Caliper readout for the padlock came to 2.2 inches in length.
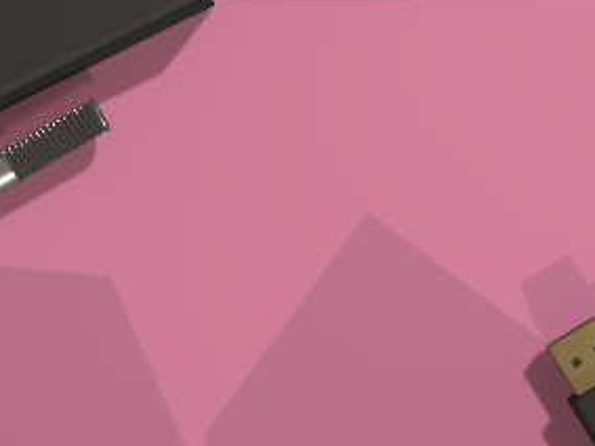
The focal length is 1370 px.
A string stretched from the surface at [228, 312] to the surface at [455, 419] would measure 2 inches.
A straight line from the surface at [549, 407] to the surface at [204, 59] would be 4 inches long.
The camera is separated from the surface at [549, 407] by 11 inches.
